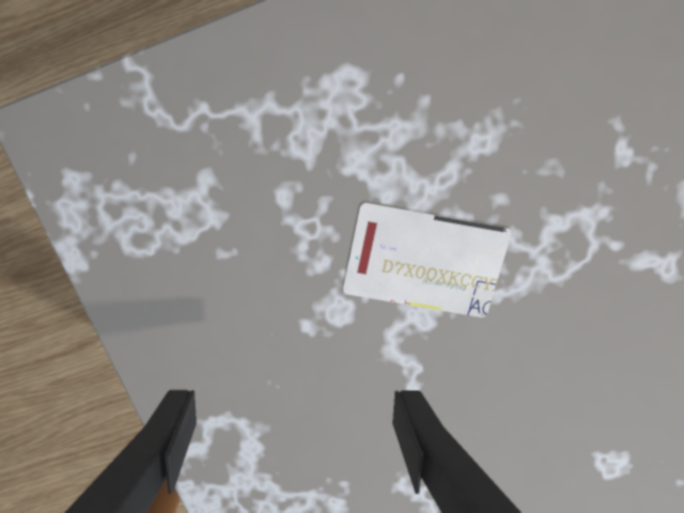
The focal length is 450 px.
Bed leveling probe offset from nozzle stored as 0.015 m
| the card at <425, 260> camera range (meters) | 0.259 |
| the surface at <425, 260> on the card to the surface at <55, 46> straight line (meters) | 0.952 |
